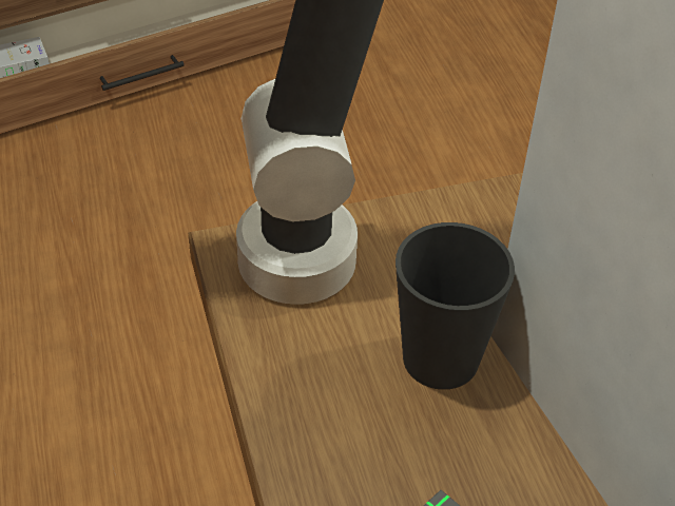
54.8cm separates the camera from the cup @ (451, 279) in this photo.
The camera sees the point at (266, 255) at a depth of 56.9cm.
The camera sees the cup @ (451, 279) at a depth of 54.8cm.
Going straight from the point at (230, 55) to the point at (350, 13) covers 131.9cm.
